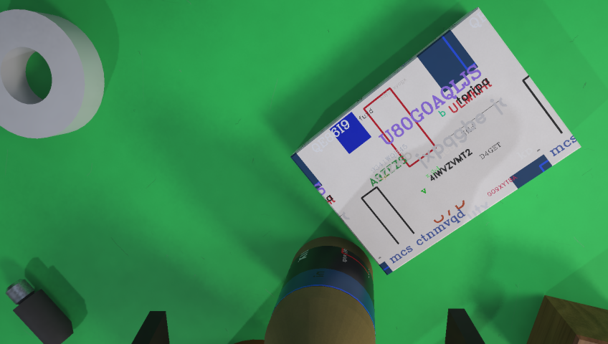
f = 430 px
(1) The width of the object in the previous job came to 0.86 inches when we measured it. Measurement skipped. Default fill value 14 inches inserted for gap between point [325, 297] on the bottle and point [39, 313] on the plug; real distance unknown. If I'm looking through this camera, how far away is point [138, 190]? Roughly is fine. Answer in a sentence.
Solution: Along the camera's viewing axis, point [138, 190] is 11 inches out.
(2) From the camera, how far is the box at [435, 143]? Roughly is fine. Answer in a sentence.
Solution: Relative to the camera, the box at [435, 143] sits at a depth of 9 inches.
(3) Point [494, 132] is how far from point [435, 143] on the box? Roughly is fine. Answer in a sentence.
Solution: The direct distance between point [435, 143] on the box and point [494, 132] works out to 1 inch.
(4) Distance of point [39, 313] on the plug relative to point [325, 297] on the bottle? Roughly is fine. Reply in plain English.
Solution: Straight-line distance, point [325, 297] on the bottle to point [39, 313] on the plug: 8 inches.
